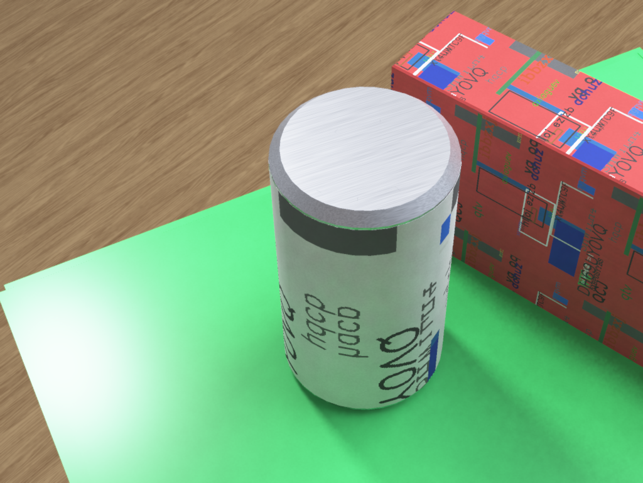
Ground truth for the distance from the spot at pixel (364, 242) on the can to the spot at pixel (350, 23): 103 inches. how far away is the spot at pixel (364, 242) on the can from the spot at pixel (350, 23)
103 inches
